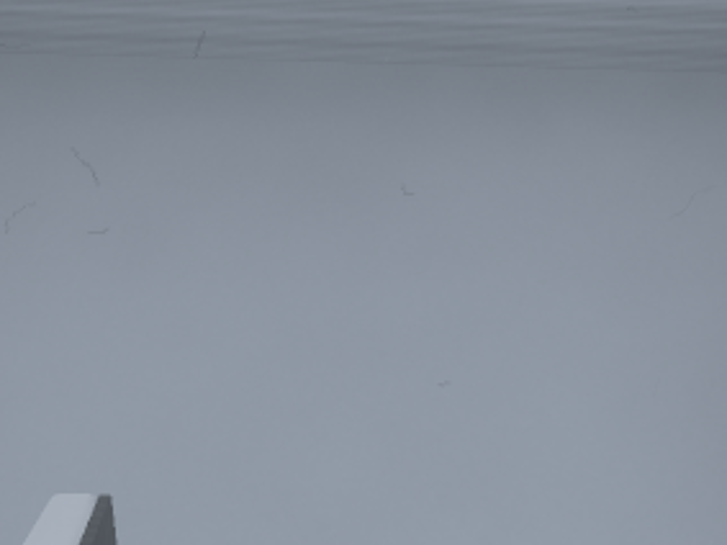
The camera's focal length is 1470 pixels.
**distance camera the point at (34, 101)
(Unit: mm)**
203

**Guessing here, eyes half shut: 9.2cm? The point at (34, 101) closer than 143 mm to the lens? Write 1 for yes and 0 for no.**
0

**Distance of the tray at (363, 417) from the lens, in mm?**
172

